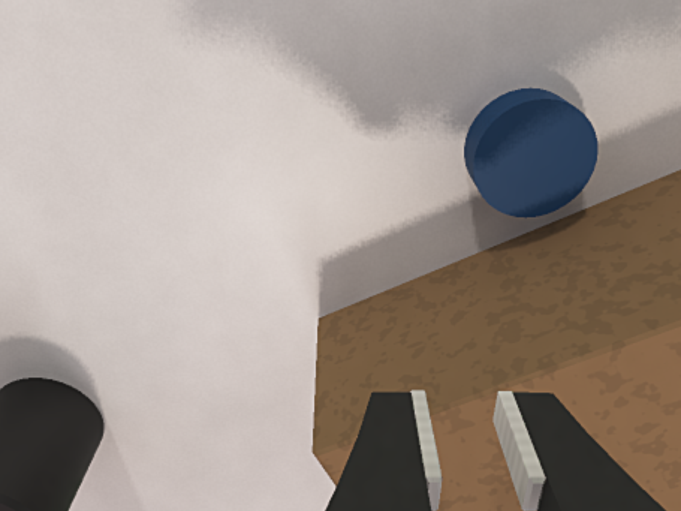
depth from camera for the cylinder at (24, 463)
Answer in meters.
Roughly 0.153 m.

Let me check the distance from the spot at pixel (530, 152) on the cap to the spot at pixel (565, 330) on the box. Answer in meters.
Roughly 0.042 m.

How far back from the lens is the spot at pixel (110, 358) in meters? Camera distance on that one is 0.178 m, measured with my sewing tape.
0.178 m.

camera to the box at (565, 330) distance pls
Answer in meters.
Roughly 0.122 m.

